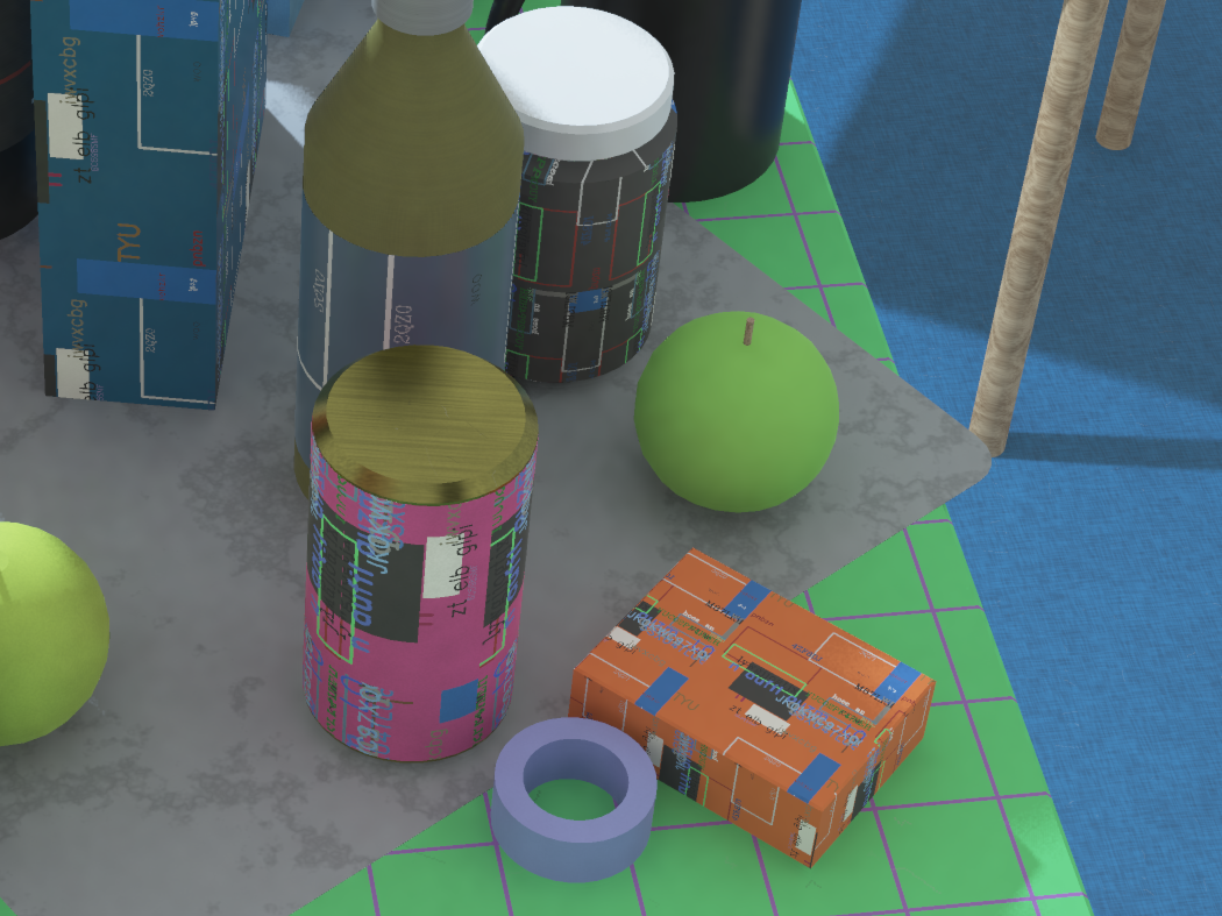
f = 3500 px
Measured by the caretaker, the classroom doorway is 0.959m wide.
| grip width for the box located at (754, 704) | 0.095m |
